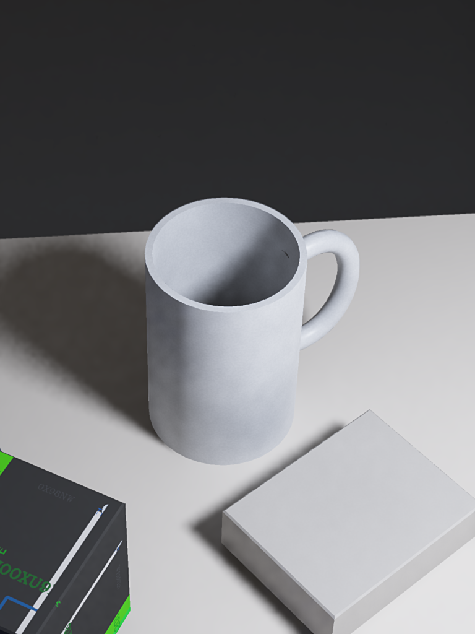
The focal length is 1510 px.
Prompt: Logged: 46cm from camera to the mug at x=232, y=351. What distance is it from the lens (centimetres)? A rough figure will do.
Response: 46cm

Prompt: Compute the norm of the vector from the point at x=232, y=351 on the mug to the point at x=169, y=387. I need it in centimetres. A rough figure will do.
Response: About 3cm

